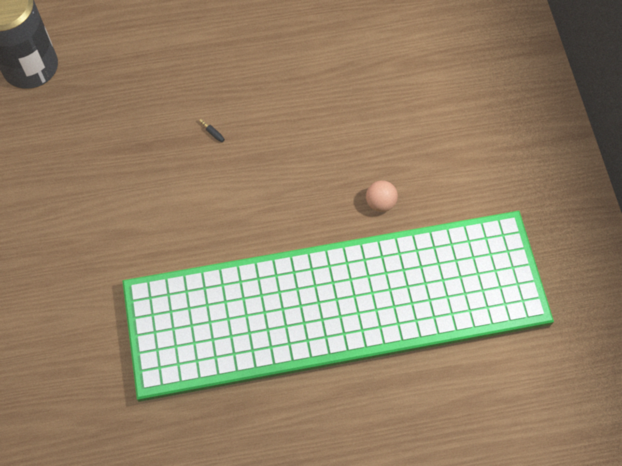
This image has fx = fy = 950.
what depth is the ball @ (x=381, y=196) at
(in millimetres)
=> 1021 mm
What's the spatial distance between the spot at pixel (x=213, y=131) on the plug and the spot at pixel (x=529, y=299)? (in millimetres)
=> 395 mm
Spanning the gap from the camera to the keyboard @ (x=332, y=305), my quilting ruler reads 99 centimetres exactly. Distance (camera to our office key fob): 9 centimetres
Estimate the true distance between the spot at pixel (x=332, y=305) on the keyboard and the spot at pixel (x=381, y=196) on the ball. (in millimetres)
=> 131 mm
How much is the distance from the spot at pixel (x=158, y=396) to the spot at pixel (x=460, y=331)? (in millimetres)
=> 315 mm
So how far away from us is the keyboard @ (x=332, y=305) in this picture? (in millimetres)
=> 990 mm
